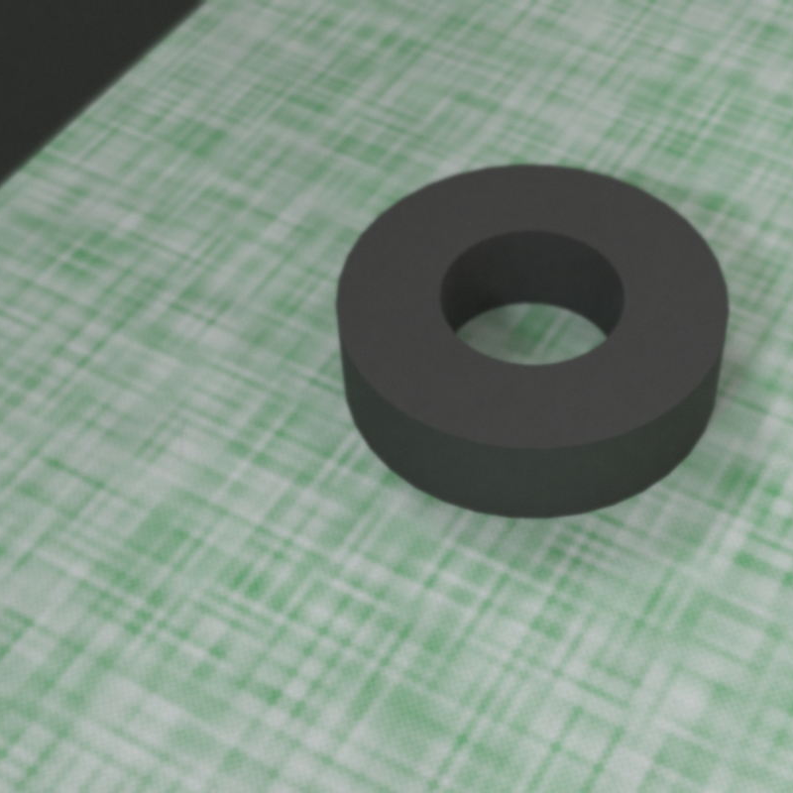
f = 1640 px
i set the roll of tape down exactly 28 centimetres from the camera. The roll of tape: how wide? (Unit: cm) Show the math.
Distance = 28.0 cm (as stated)
Opposite edges: (339, 341), (725, 341)
Size in pixels = 725 - 339 = 386 px
Actual size = distance × size in pixels / focal length = 28.0 × 386 / 1640 = 6.6 cm
